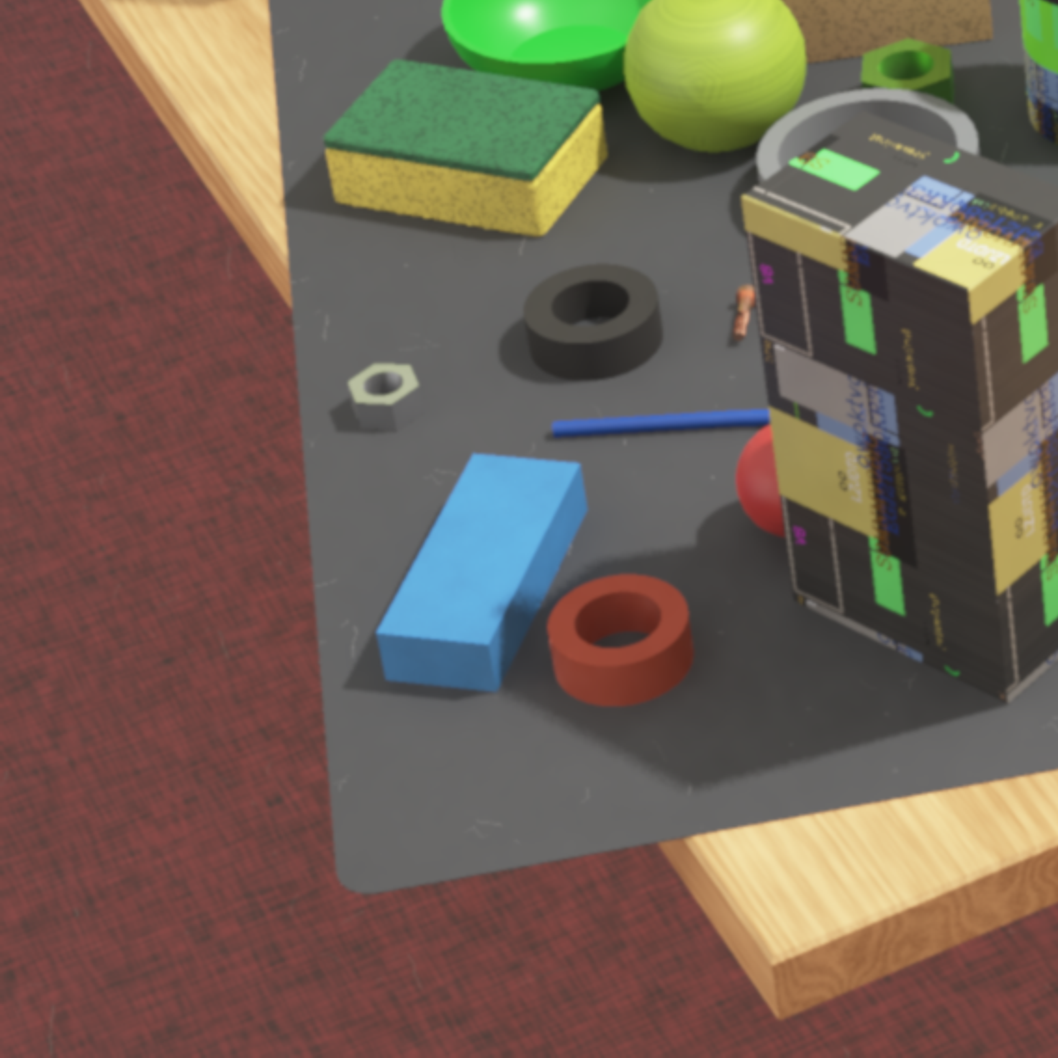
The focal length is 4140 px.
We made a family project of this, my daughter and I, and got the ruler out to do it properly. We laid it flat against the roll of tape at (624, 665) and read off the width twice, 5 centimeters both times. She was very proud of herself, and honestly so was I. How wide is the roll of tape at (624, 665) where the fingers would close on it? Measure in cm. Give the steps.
Actual span = 5.0 cm (given)
There's nothing to calculate: the width is 5.0 cm.
